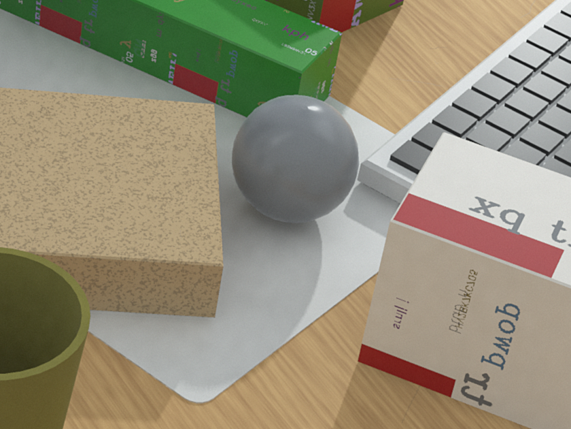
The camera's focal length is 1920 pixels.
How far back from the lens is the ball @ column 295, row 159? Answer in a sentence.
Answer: It's roughly 826 mm from the lens.
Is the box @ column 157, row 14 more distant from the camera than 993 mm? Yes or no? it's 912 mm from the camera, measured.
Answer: no
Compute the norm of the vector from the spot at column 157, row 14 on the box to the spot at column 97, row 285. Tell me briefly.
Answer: Straight line: 173 mm.
